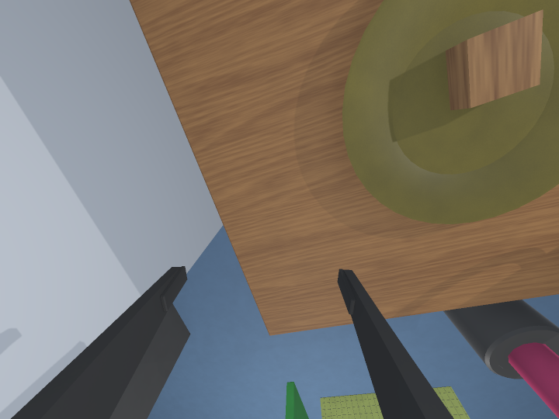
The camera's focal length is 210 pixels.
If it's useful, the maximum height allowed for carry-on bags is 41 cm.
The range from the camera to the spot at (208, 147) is 21.1 cm.
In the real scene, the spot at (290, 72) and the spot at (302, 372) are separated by 154.6 cm, point to point.
